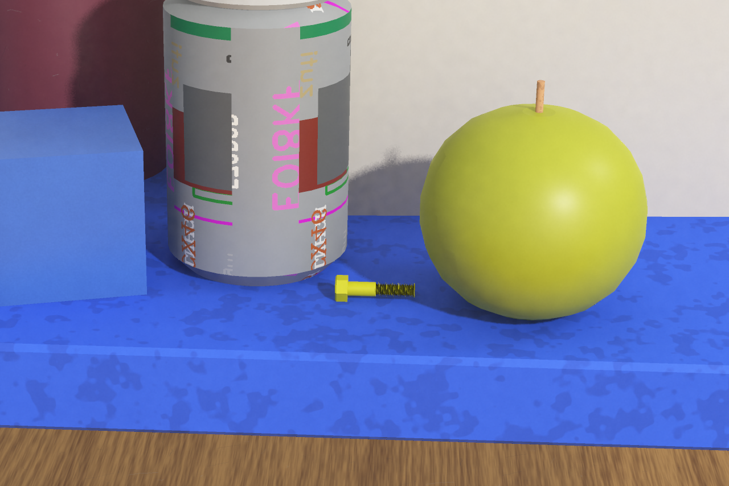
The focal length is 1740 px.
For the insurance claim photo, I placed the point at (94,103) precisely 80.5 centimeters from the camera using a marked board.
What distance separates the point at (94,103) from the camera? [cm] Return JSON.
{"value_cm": 80.5}
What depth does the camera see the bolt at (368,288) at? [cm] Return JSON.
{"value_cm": 70.3}
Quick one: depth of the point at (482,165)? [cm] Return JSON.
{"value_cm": 65.5}
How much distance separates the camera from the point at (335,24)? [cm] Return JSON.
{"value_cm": 68.7}
